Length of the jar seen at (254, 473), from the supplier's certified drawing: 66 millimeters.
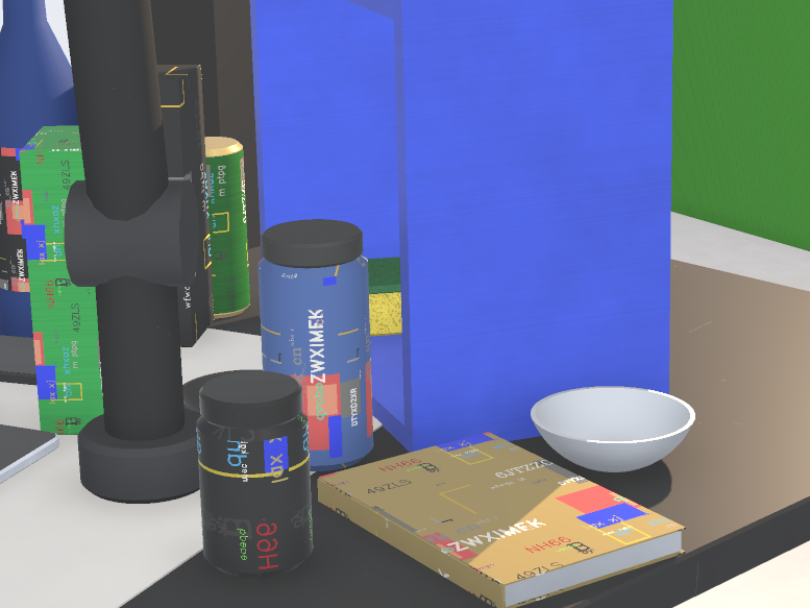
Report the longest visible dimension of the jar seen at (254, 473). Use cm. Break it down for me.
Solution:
True size ~ 6.6 cm (from the question)
So the length is 6.6 cm.
